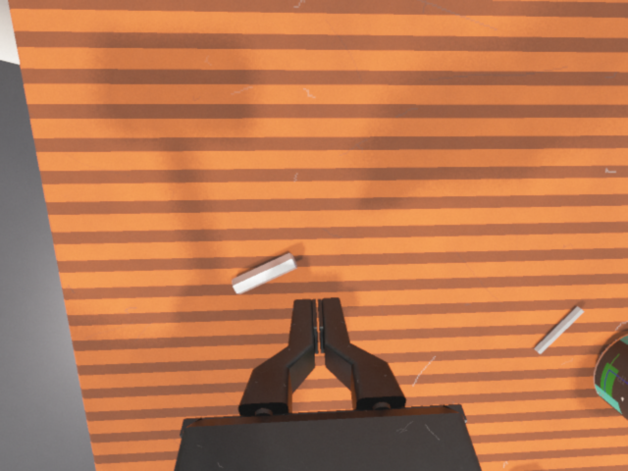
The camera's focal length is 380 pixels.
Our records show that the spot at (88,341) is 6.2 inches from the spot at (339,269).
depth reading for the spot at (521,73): 8.2 inches.
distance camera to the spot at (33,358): 47.8 inches.
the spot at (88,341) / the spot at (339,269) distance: 6.2 inches.
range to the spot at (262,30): 7.6 inches.
